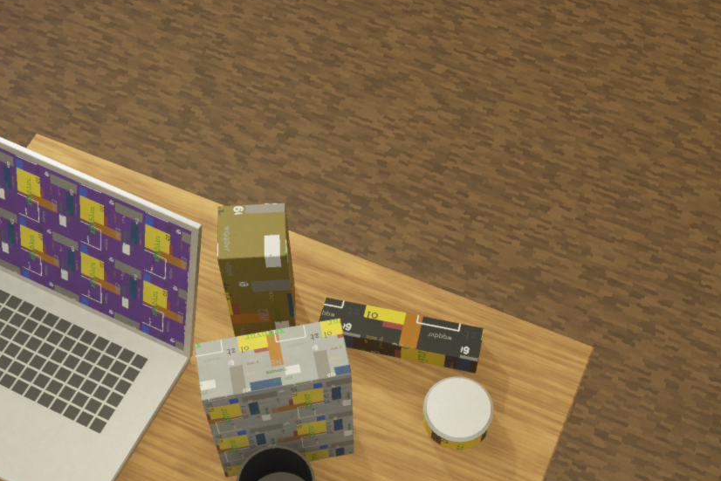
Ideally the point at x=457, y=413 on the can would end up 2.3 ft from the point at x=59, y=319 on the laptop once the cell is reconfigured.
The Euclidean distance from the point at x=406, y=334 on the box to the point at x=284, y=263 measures 0.7 ft.
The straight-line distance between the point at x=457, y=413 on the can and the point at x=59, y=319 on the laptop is 1.7 ft.
